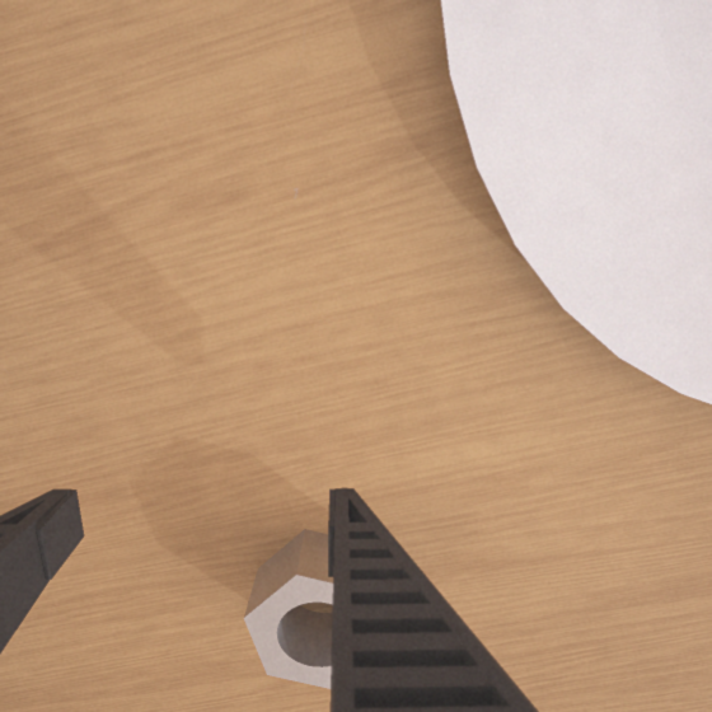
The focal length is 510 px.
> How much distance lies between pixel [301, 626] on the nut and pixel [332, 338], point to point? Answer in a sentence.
A string stretched from pixel [301, 626] on the nut to pixel [332, 338] would measure 95mm.
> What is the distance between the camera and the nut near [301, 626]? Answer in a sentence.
Along the camera's viewing axis, the nut near [301, 626] is 164mm out.
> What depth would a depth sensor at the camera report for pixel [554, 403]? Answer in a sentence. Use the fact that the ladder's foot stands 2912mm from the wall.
Along the camera's viewing axis, pixel [554, 403] is 146mm out.
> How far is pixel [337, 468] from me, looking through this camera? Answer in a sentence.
In camera coordinates, pixel [337, 468] has a depth of 154mm.
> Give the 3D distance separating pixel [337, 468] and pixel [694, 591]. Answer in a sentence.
As the crow flies, pixel [337, 468] to pixel [694, 591] is 124mm.
